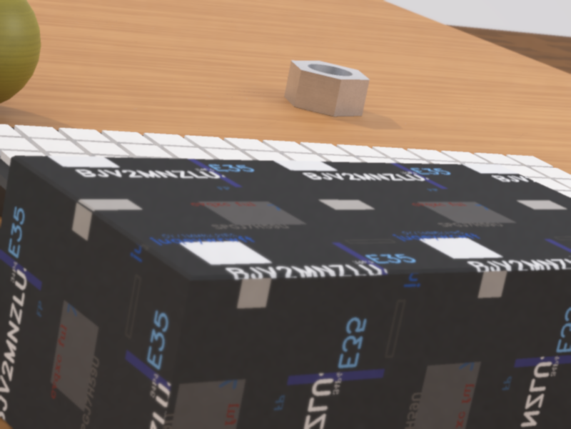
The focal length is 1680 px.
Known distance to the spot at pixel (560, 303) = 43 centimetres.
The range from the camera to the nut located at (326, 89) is 87.5 centimetres.
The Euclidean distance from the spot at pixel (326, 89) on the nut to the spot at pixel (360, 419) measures 48.6 centimetres.
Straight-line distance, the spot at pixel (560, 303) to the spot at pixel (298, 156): 28.5 centimetres.
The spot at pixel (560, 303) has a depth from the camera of 43 centimetres.
